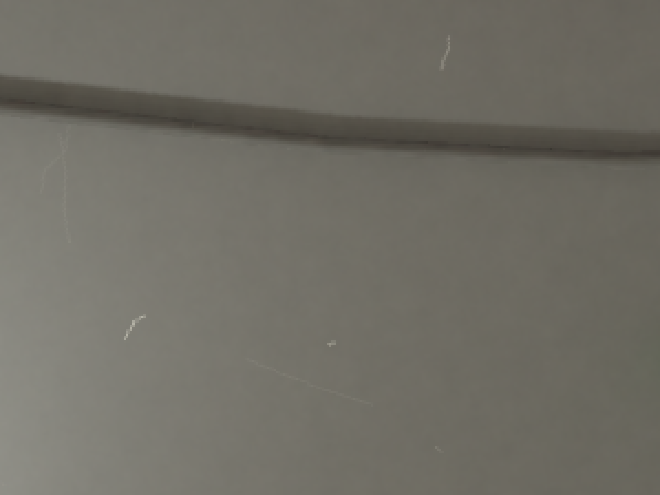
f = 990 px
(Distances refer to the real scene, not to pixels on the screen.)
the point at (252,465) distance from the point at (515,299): 3.1 in
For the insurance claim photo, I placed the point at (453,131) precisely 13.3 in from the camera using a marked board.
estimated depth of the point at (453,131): 13.3 in
